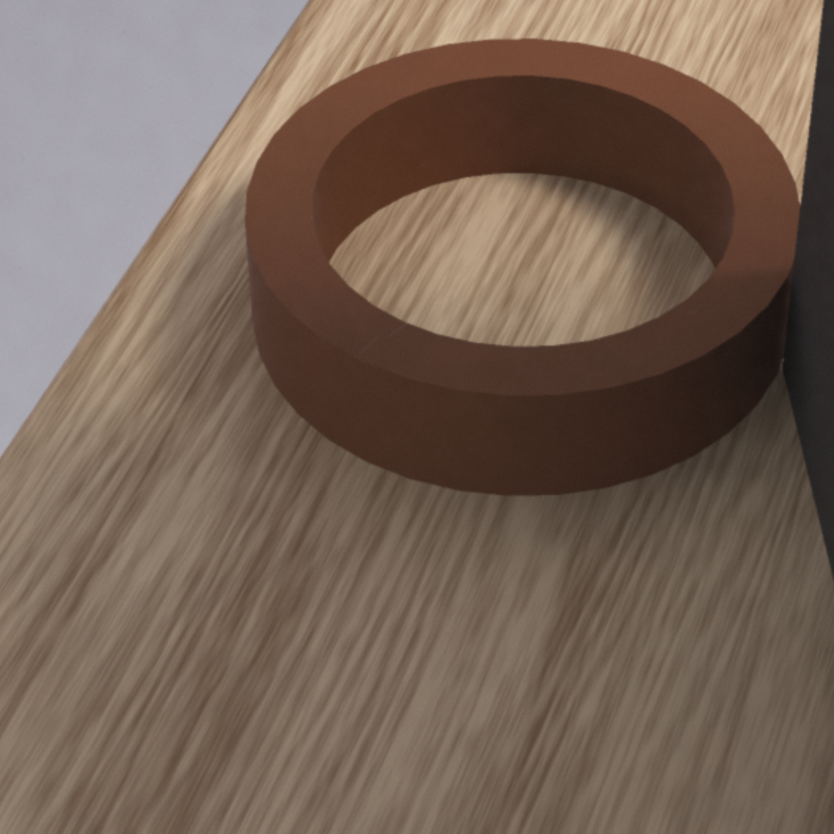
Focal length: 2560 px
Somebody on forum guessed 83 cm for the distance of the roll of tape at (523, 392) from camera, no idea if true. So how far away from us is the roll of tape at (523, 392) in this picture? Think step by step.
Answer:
Real span ≈ 9.5 cm
Opposite edges: (249, 267), (792, 267)
Apparent span = 792 - 249 = 543 px
Depth = focal length * real span / apparent span = 2560 * 9.5 / 543 = 44.8 cm
